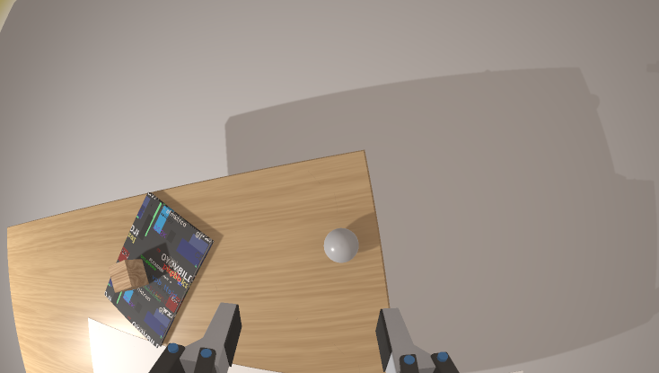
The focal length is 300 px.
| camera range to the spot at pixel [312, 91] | 119 cm |
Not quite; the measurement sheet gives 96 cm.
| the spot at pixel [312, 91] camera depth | 96 cm |
